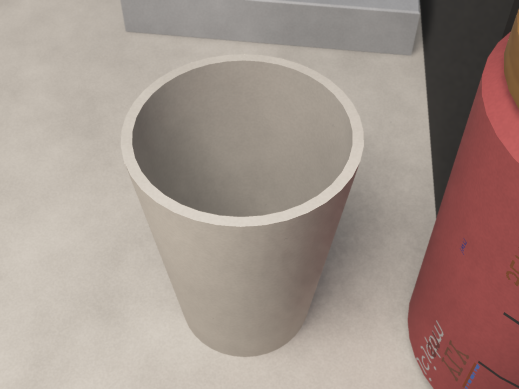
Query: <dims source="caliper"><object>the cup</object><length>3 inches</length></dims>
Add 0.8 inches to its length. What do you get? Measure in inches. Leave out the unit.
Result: 3.8
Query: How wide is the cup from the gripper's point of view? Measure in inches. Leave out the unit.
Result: 2.1
